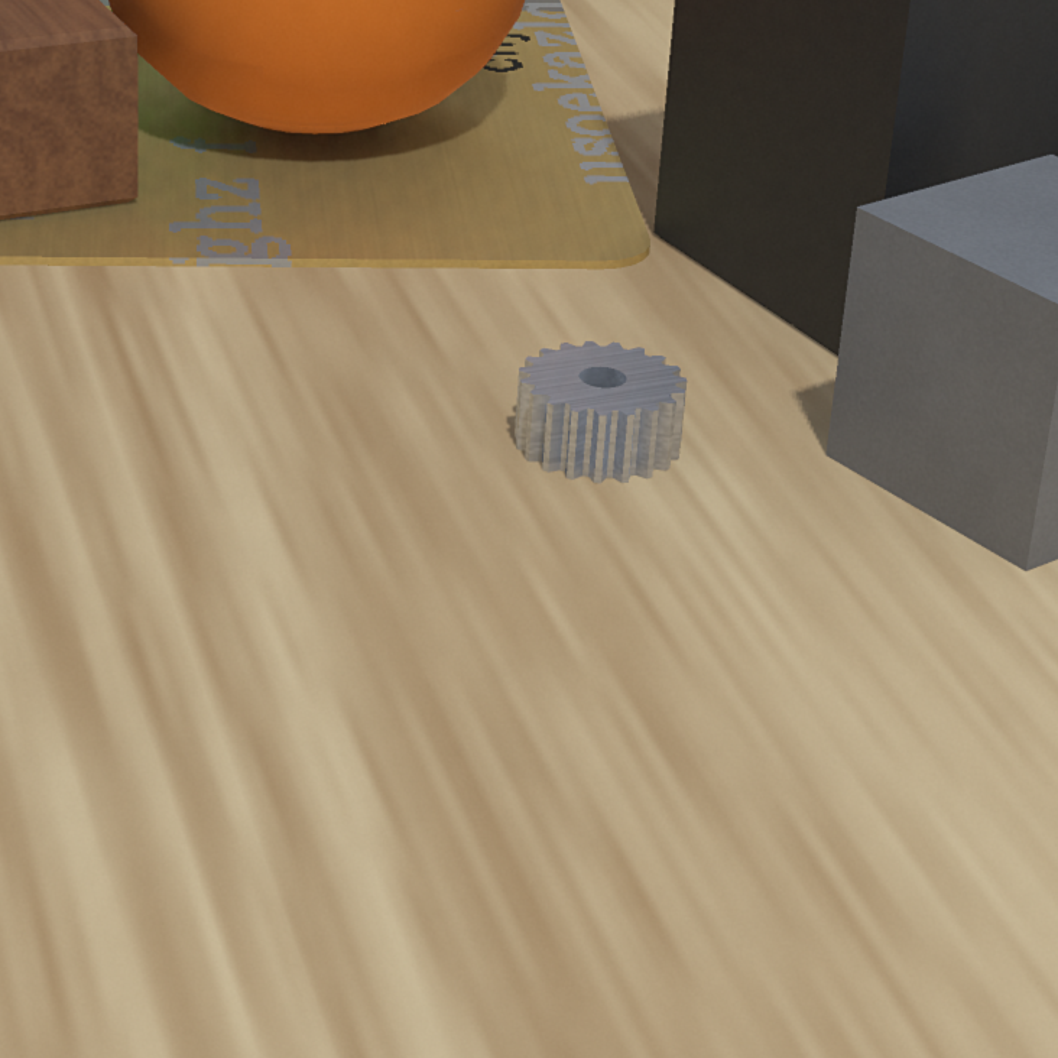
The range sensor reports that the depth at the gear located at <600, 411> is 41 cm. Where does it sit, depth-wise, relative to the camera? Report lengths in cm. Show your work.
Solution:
Depth ≈ 41.0 cm (as stated)
There's nothing to calculate: the depth is 41.0 cm.
